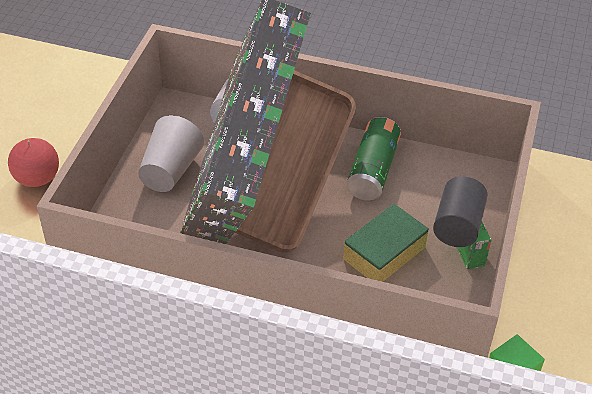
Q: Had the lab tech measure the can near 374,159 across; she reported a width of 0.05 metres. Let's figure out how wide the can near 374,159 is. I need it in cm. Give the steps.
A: Actual span ≈ 5.0 cm (from the question)
So the width is 5.0 cm.
